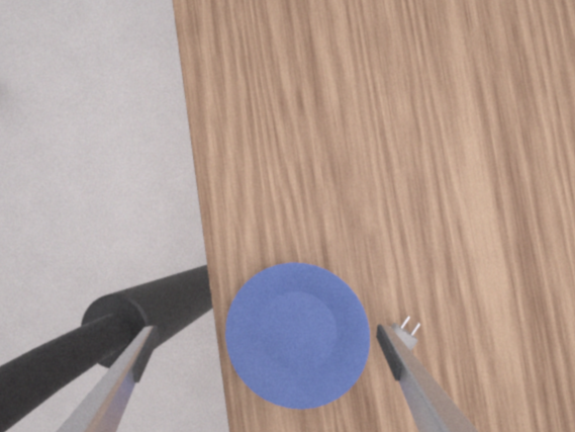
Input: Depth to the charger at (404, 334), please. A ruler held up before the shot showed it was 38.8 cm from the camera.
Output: 38.8 cm
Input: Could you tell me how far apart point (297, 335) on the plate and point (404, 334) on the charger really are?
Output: 11.7 cm
